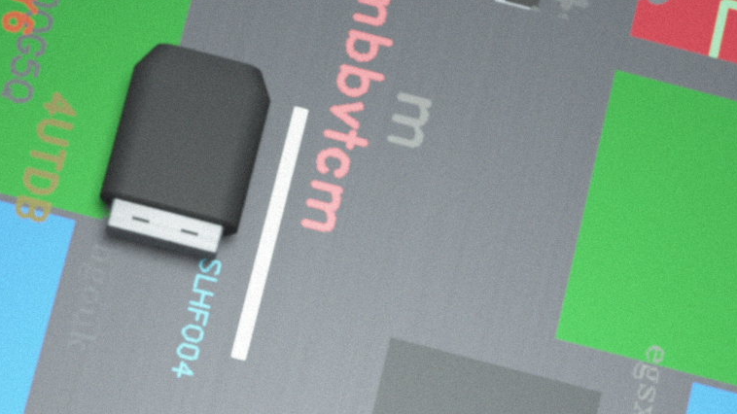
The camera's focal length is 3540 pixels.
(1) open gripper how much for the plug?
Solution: 1.2 inches.
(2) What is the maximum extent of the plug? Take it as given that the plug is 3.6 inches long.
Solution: 3.6 inches.
